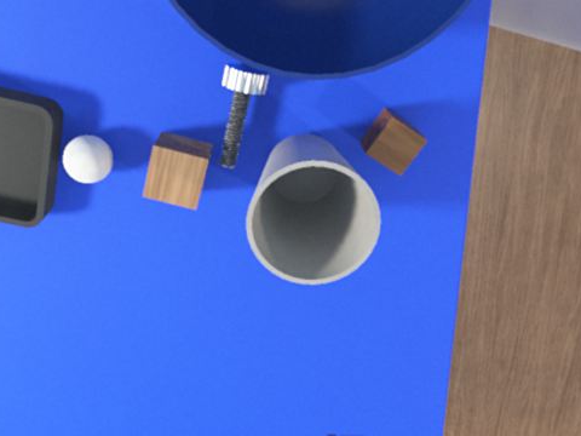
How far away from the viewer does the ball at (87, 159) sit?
The camera sees the ball at (87, 159) at a depth of 39.2 centimeters.
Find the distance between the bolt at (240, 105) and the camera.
Along the camera's viewing axis, the bolt at (240, 105) is 39.3 centimeters out.
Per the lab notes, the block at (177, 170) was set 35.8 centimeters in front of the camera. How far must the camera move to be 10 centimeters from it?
That comes to 25.8 centimeters.
